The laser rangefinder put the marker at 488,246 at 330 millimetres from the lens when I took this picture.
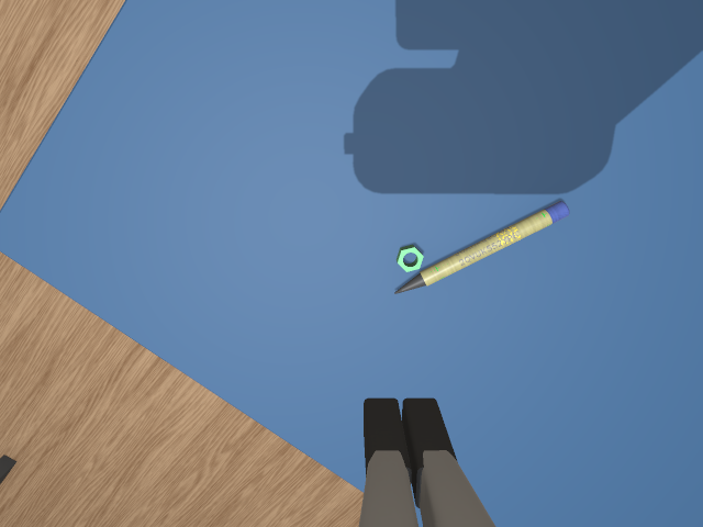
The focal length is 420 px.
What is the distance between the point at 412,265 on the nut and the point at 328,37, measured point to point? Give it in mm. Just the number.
179
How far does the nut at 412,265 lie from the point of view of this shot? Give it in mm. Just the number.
341
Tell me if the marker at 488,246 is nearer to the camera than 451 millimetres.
yep
